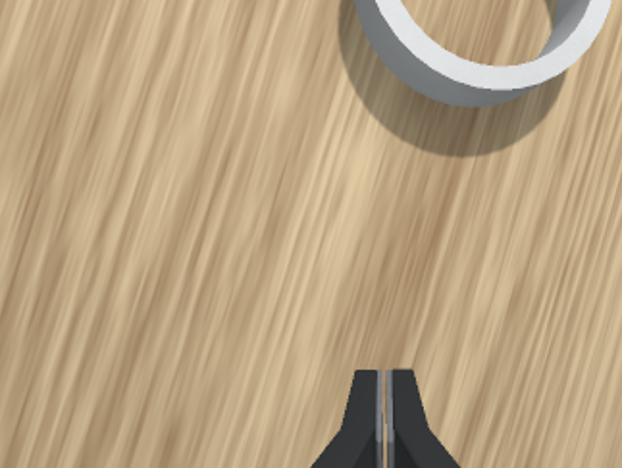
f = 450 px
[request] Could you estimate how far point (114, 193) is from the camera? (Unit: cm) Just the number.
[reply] 16.9
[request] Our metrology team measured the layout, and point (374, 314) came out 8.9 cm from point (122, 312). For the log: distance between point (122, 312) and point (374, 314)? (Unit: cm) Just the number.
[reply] 8.9
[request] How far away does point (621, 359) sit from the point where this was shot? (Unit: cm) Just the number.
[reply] 17.5
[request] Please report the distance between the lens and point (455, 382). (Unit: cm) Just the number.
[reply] 17.3
